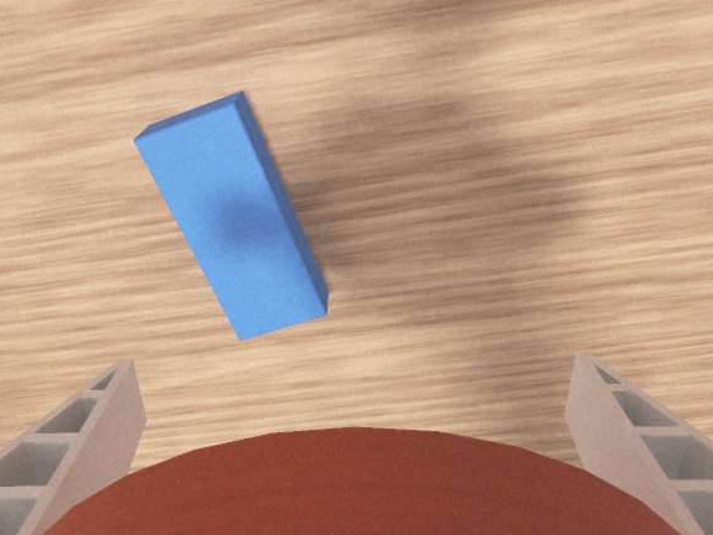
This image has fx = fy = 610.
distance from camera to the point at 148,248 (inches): 9.5
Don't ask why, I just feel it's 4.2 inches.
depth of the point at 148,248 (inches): 9.5
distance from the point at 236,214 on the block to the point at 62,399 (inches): 5.4
